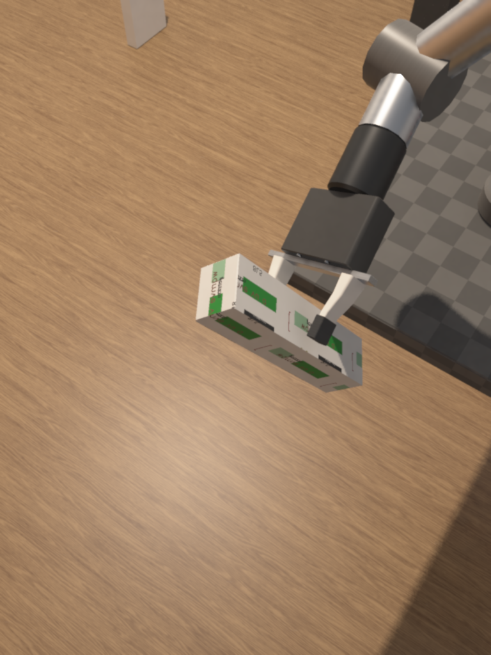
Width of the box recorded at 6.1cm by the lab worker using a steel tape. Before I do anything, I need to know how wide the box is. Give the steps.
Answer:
Real size: about 6.1 cm (as stated)
There's nothing to calculate: the width is 6.1 cm.
